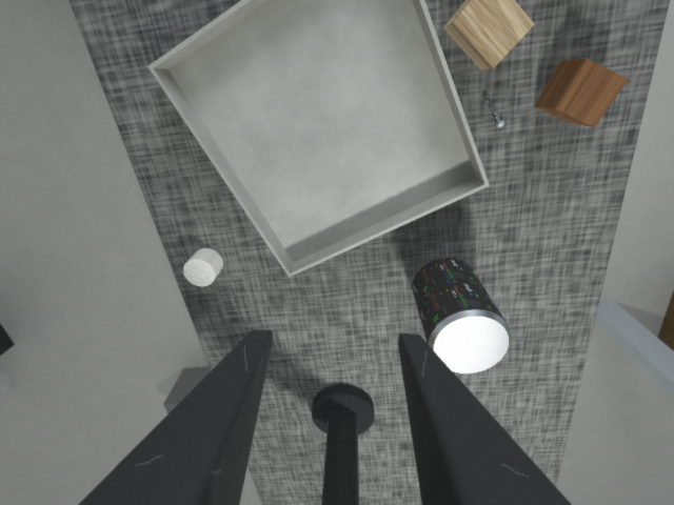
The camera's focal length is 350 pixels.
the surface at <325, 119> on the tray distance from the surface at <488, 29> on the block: 0.151 metres.
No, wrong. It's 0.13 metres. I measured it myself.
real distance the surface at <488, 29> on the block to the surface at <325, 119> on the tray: 0.13 metres.
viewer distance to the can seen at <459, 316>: 0.262 metres.
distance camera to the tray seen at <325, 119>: 0.29 metres.
